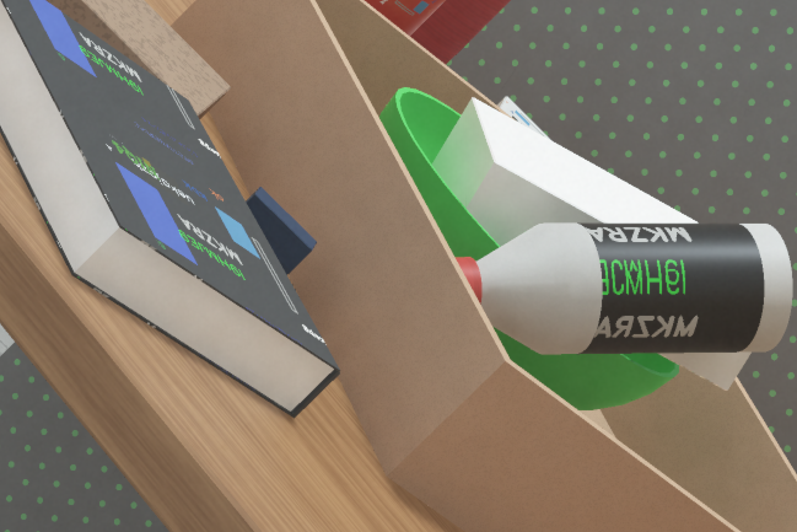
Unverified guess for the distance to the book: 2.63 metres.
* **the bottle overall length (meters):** 0.16
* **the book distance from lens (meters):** 1.91
